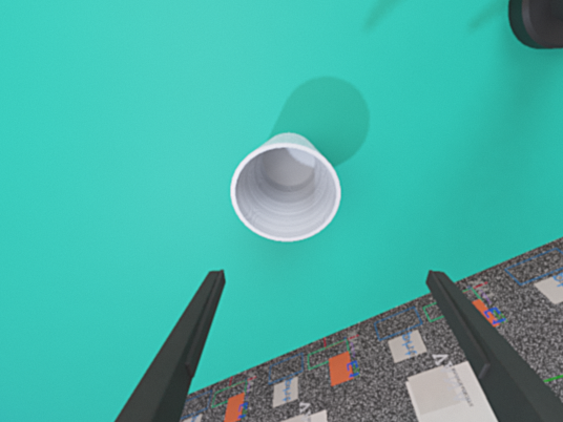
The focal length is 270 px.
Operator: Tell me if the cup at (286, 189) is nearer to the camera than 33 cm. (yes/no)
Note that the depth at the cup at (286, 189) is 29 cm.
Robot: Yes.
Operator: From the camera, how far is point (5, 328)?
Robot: 44 cm.
